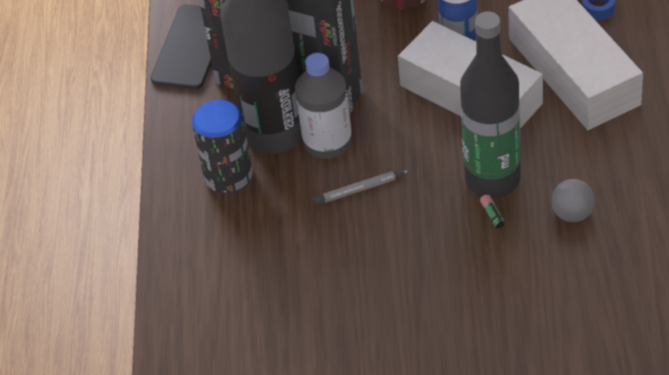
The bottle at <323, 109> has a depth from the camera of 2.38 metres.
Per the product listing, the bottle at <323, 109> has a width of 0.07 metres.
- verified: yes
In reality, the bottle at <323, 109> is 0.07 metres wide.
